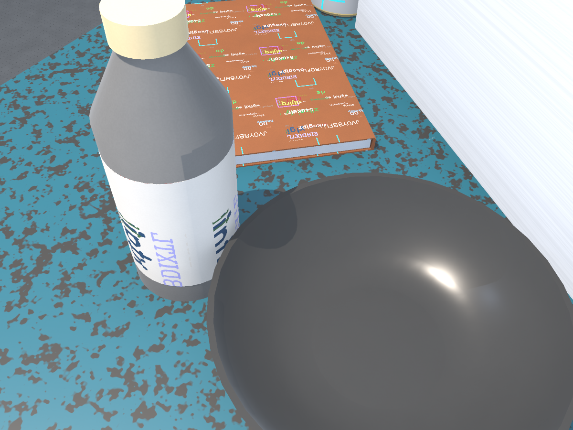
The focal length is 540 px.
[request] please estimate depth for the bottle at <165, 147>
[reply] 20.9 cm
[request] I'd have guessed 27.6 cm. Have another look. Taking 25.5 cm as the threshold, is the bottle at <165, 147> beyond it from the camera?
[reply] nope
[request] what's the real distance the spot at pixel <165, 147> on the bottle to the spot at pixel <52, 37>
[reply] 204.3 cm
